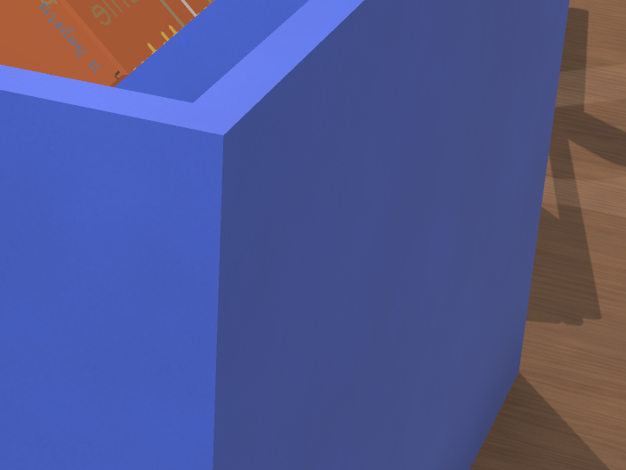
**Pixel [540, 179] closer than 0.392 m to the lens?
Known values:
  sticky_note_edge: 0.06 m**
no

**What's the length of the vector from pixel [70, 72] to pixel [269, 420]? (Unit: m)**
0.09 m

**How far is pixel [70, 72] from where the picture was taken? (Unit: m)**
0.362 m

